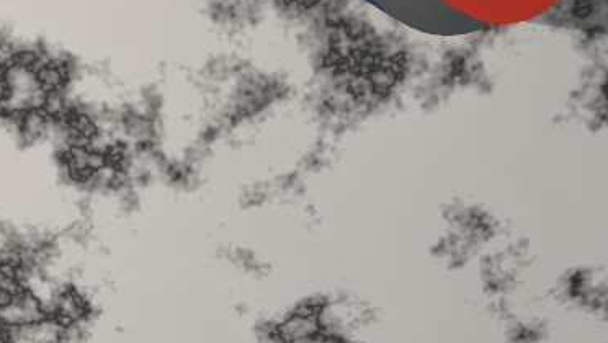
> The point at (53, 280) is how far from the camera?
35.6 cm
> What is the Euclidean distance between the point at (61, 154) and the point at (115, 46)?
5 cm
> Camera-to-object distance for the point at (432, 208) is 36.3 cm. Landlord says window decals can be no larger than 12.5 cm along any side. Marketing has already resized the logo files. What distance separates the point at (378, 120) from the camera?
35 cm
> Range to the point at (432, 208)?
36.3 cm
